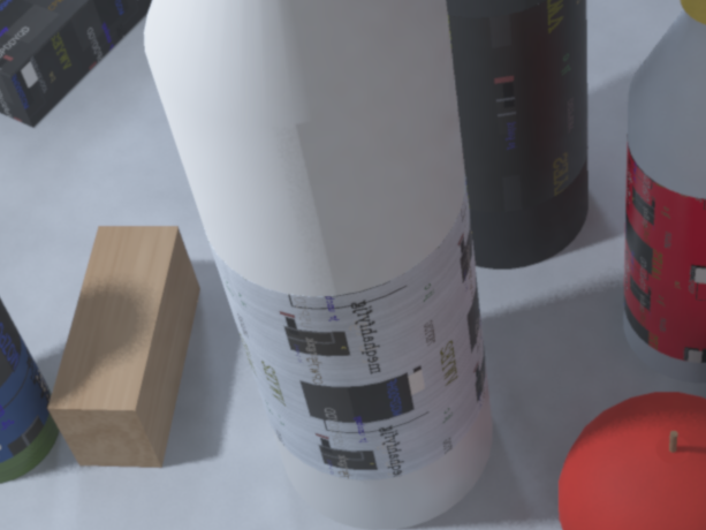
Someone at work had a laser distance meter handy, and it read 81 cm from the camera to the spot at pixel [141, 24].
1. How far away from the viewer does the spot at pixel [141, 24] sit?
81 cm
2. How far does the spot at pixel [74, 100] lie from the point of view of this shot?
about 77.9 cm
